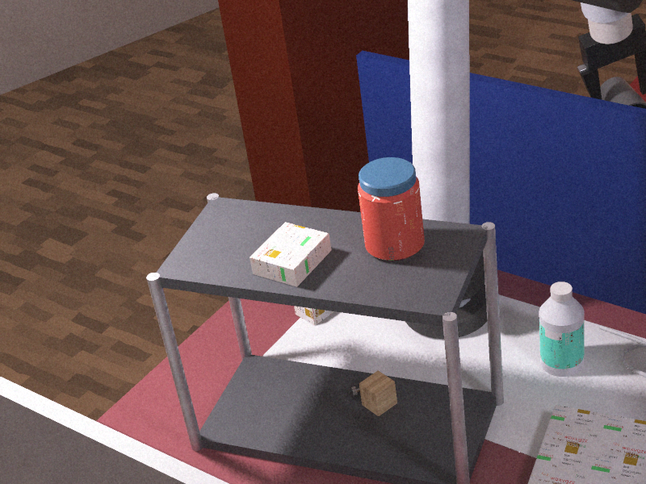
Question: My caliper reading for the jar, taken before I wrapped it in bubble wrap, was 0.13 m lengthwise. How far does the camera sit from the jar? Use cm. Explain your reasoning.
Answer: True span = 13.0 cm (given)
Endpoints: (385, 157), (395, 260)
Span in the image = √((395 − 385)² + (260 − 157)²) = 103 px
Focal length ≈ 1200 px
Distance = focal length × true span ÷ span in the image = 1200 × 13.0 ÷ 103 = 151.5 cm
